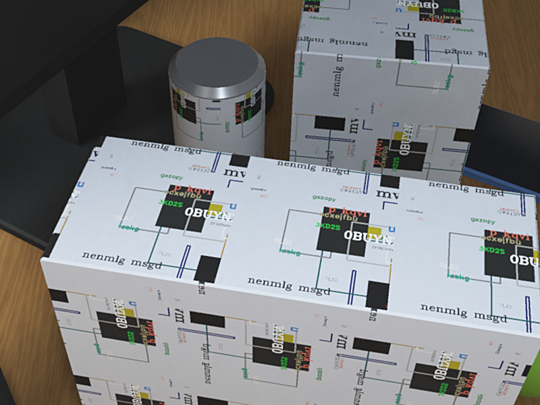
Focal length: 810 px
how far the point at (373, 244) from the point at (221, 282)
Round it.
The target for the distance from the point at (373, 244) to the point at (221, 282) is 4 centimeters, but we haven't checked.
roughly 5 centimeters
